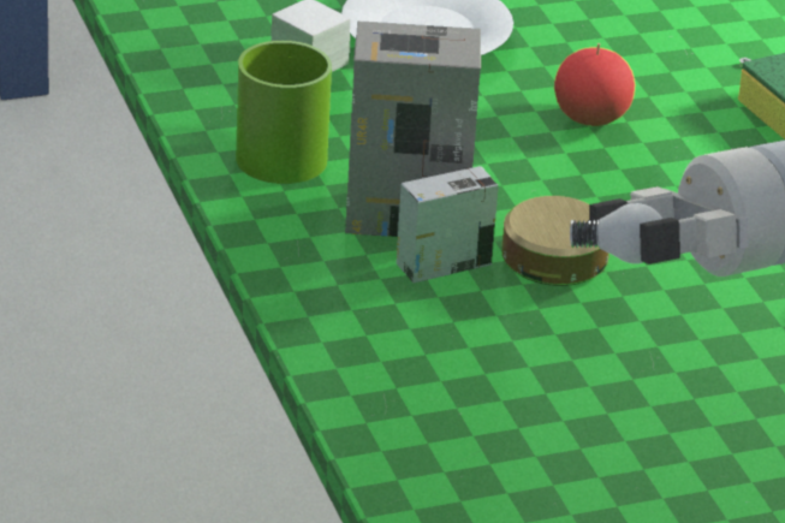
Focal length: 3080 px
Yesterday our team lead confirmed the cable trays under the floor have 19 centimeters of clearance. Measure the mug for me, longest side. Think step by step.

Distance from the camera ≈ 251.3 cm
Edge pixels: (281, 183), (285, 41)
Apparent size = √((285 − 281)² + (183 − 41)²) = 142 px
Physical size = distance from the camera × apparent size / focal length = 251.3 × 142 / 3080 = 11.6 cm
